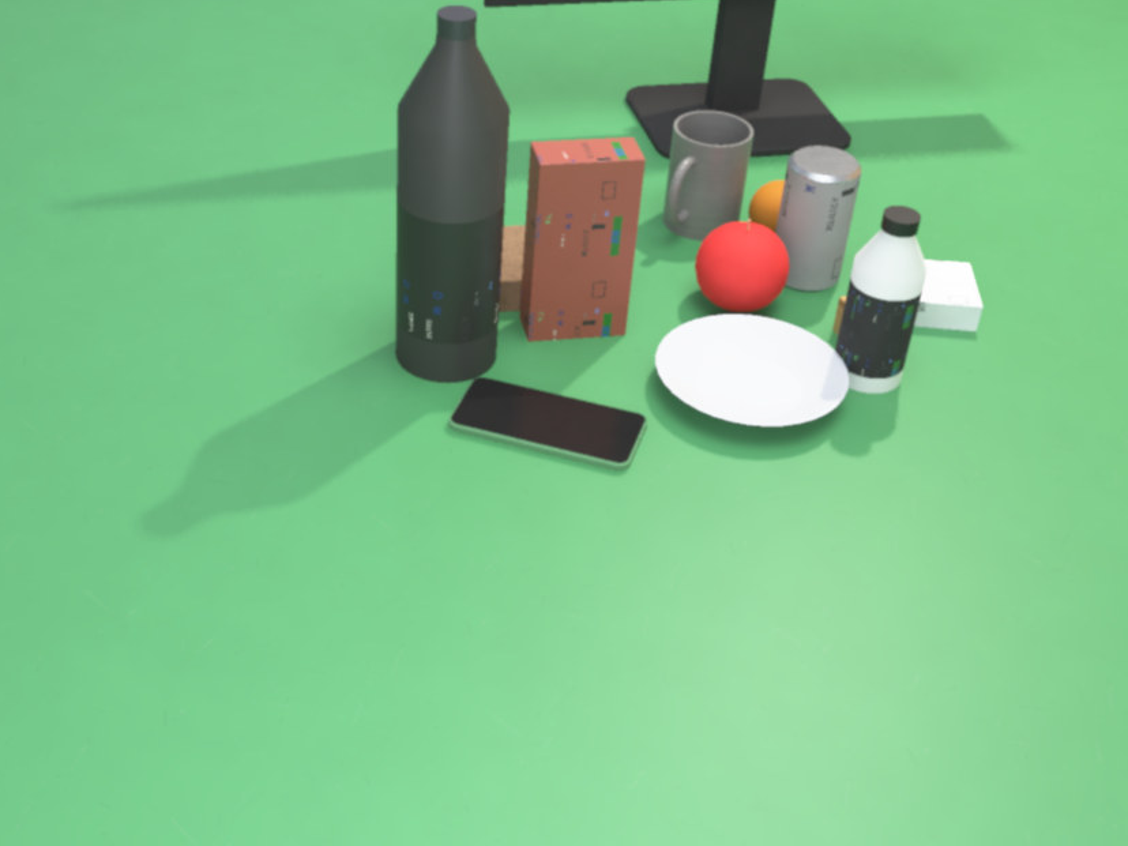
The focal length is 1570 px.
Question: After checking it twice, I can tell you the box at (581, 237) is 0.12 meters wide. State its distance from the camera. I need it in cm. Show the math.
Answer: True span ≈ 12.0 cm (from the question)
Edges: (524, 236), (636, 243)
Span in pixels = sqrt((636 - 524)^2 + (243 - 236)^2) = 112 px
Distance from the camera = focal length * true span / span in pixels = 1570 * 12.0 / 112 = 168.2 cm
